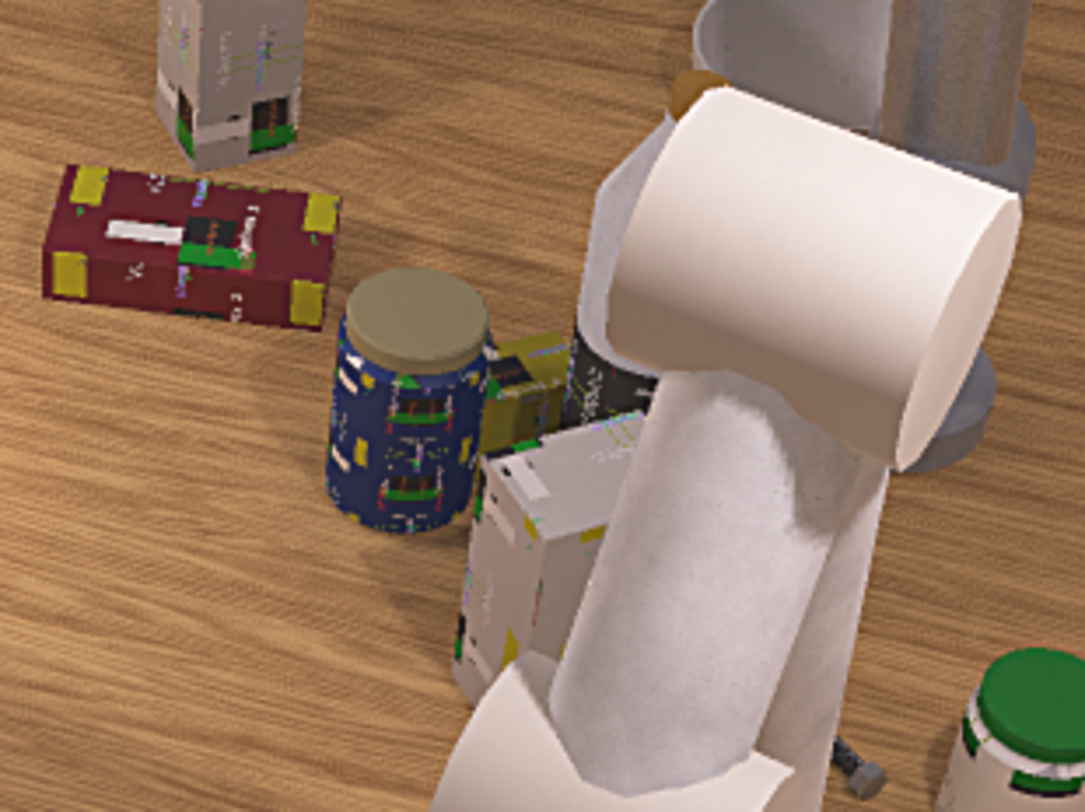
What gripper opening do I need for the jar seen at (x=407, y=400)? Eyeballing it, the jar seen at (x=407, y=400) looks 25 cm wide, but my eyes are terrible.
Approx. 8 cm
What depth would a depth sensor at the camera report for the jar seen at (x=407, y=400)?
Approx. 165 cm
